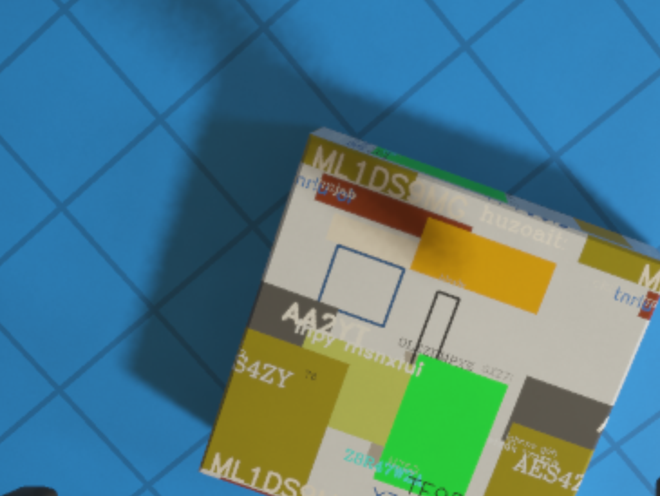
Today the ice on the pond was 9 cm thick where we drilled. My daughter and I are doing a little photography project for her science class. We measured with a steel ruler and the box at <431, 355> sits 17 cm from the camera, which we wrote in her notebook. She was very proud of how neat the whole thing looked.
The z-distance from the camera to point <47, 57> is 19 cm.
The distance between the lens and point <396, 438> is 17 cm.
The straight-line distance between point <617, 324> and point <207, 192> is 9 cm.
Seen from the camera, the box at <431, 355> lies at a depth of 17 cm.
